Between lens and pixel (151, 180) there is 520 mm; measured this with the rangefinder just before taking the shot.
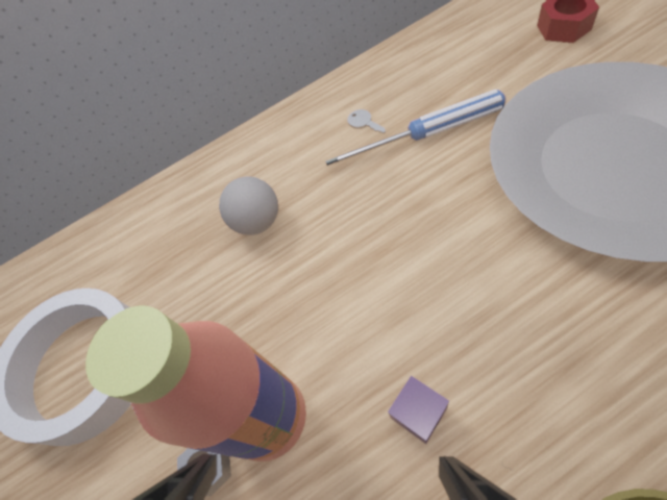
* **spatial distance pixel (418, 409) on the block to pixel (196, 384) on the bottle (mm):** 168
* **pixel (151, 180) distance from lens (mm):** 520
